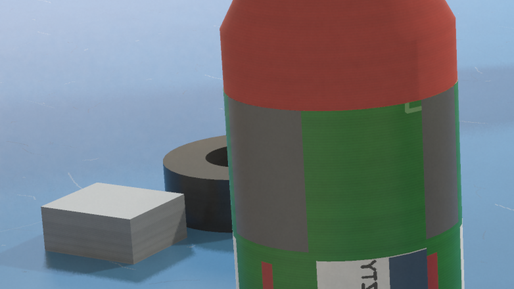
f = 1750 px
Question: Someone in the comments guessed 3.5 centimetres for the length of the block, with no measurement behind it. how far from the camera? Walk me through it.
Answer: True size ≈ 4.9 cm
Endpoints: (41, 213), (186, 232)
Apparent size = sqrt((186 - 41)^2 + (232 - 213)^2) = 146 px
Depth = focal length * true size / apparent size = 1750 * 4.9 / 146 = 58.7 cm
